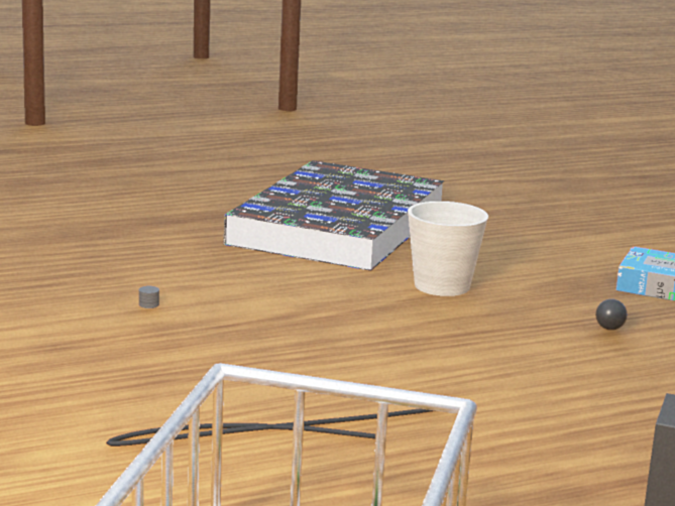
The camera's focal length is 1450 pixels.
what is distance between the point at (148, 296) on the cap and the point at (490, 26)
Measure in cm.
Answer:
My estimate is 170.4 centimeters.
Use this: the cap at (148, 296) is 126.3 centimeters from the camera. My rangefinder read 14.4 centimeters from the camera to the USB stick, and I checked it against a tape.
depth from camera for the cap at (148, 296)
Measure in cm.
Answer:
126.3 centimeters, as you mentioned.
